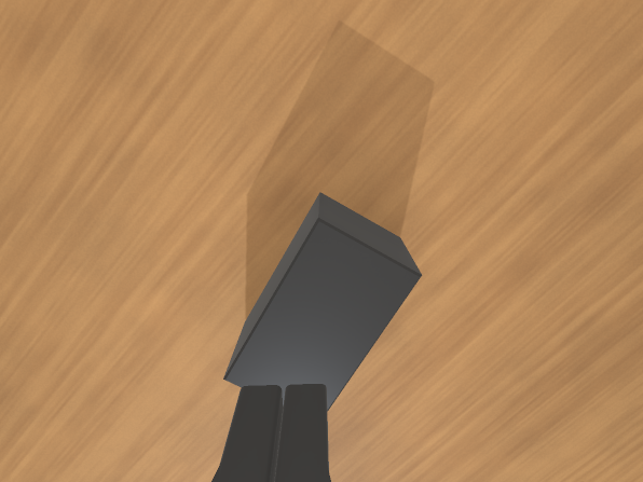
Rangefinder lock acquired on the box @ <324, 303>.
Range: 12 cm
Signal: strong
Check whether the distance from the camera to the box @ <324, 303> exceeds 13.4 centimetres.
no

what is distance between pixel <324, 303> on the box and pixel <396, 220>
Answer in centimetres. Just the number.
4.8

